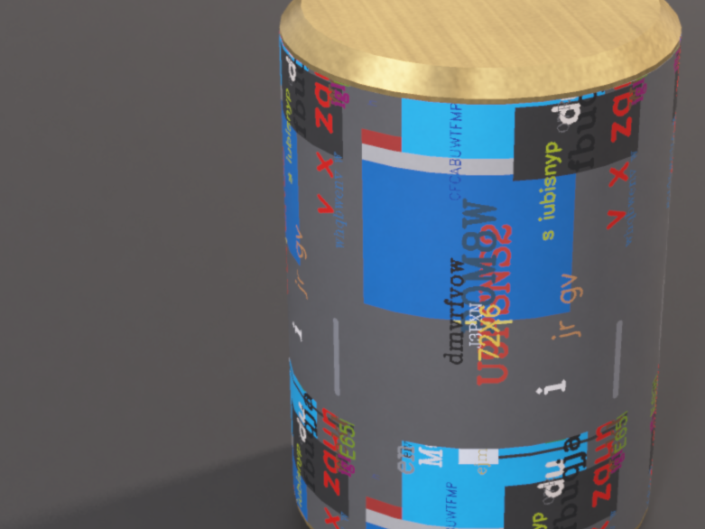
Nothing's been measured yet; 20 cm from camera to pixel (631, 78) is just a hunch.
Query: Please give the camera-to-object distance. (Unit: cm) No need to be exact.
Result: roughly 35 cm
